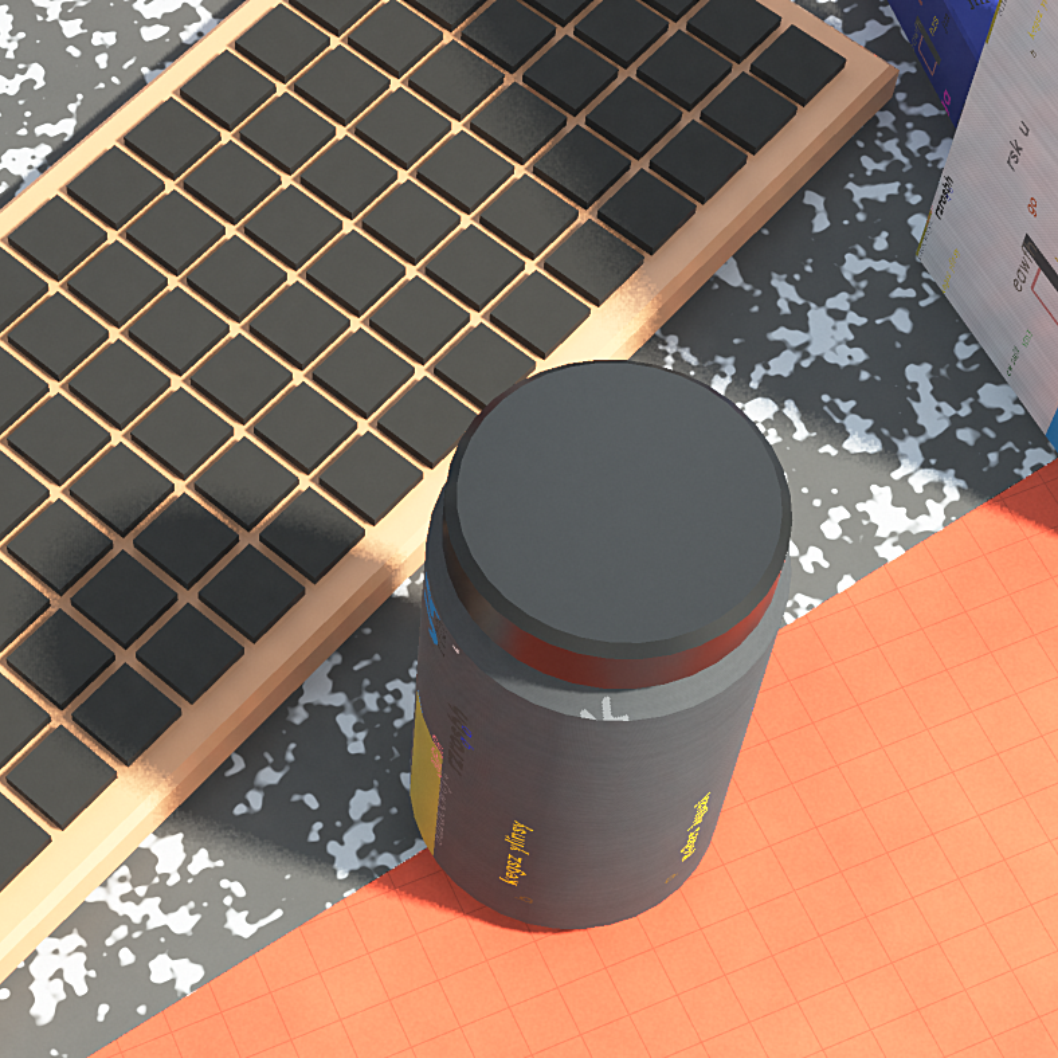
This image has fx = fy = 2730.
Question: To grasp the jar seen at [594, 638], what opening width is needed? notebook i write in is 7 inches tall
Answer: 2.4 inches

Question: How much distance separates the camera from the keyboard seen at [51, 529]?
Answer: 22.9 inches

